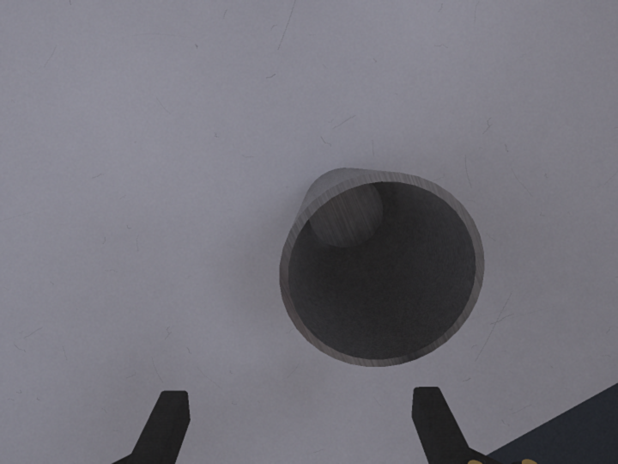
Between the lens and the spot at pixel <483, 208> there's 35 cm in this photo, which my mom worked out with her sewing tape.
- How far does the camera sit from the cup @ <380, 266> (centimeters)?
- 30.1cm.
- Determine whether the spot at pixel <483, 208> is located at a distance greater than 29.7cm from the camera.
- Yes.
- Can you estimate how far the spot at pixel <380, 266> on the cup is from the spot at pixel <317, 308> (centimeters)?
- 8.1cm.
